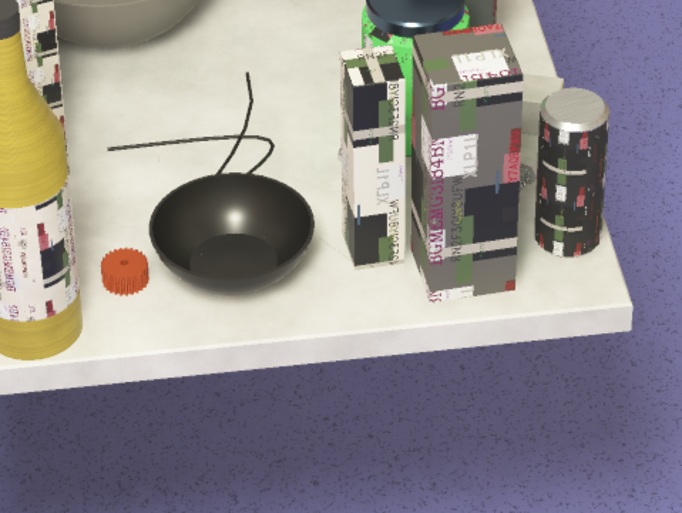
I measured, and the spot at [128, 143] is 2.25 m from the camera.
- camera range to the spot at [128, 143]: 2.25 m
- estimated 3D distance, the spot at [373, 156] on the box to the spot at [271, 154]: 0.2 m
